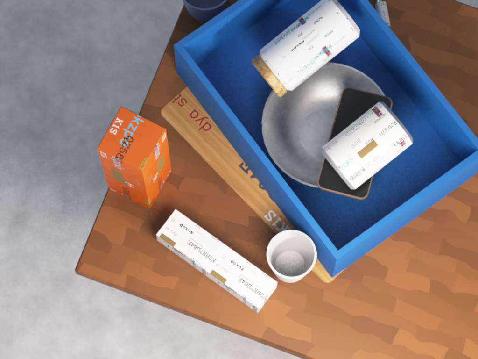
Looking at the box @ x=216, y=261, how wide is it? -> 0.05 metres
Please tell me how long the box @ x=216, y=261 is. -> 0.18 metres
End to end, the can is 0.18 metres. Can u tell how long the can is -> 0.18 metres
